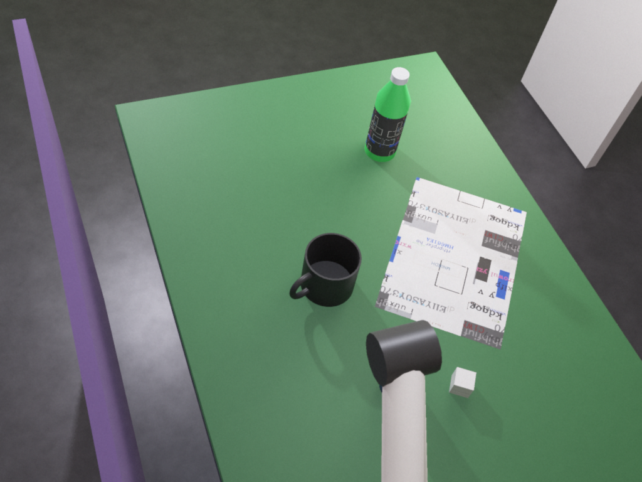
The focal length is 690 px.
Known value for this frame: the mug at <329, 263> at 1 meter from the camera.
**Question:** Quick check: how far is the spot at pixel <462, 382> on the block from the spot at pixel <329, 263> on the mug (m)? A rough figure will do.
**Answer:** 0.25

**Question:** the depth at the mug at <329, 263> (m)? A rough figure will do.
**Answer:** 1

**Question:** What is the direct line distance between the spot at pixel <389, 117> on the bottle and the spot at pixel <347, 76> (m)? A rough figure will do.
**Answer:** 0.23

